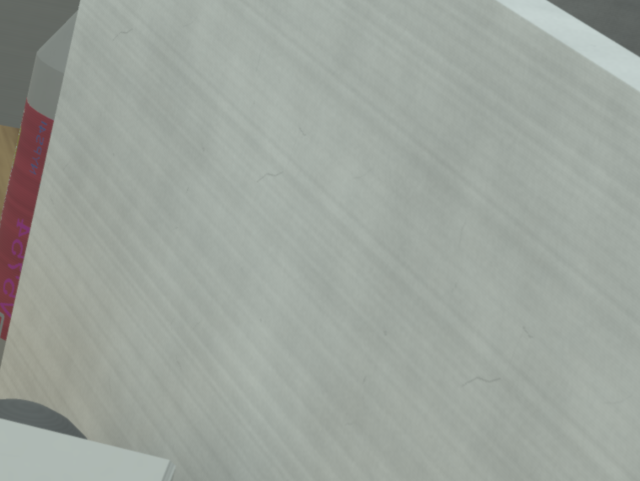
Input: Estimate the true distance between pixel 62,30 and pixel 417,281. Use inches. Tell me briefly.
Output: About 11.5 inches.
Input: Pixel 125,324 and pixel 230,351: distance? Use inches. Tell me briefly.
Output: Estimated: 2.9 inches.
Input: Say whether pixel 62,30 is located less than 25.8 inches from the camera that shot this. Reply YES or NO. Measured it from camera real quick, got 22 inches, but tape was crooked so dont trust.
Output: NO.
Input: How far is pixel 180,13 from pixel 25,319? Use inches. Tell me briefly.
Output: About 4.6 inches apart.
